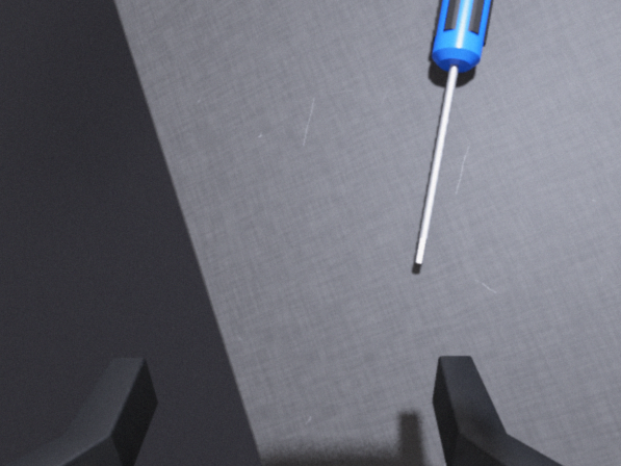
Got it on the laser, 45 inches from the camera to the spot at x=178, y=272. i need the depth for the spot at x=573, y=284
6.5 inches.
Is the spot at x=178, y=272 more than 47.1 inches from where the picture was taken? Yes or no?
No.
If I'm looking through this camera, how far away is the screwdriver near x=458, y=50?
6.7 inches.
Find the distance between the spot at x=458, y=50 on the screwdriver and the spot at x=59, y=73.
54.7 inches.
